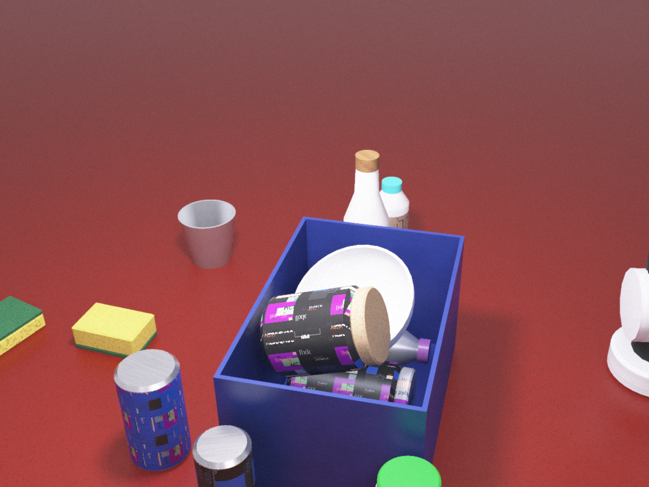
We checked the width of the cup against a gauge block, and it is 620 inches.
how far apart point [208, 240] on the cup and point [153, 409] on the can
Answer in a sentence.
My estimate is 15.1 inches.

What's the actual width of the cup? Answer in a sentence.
That 620 inches doesn't fit this picture. I'd estimate 2.8 inches.

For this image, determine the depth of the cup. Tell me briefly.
About 45.4 inches.

